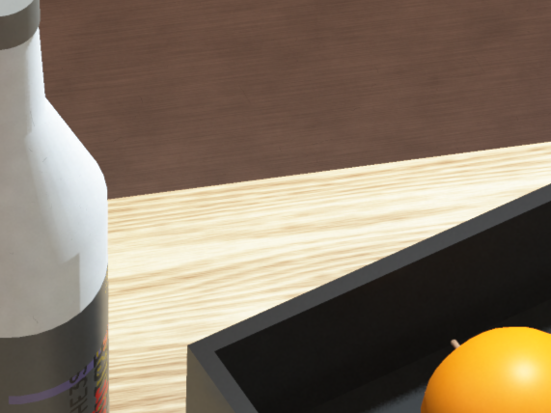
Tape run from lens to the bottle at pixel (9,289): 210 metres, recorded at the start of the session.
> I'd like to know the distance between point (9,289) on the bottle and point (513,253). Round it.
Around 0.3 metres.
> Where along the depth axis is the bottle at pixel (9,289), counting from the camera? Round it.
That 210 metres doesn't fit this picture. I'd estimate 1.2 metres.
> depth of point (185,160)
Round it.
Around 2.6 metres.
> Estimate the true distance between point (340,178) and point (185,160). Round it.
Around 1.1 metres.
